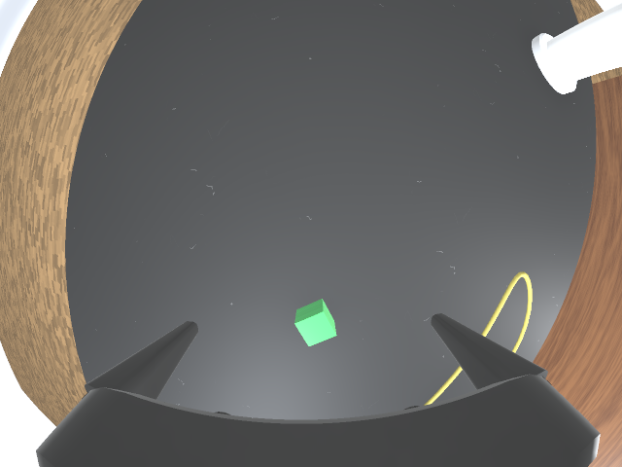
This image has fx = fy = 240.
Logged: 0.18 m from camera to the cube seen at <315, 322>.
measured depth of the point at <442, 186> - 0.187 m
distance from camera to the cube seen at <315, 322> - 0.18 m
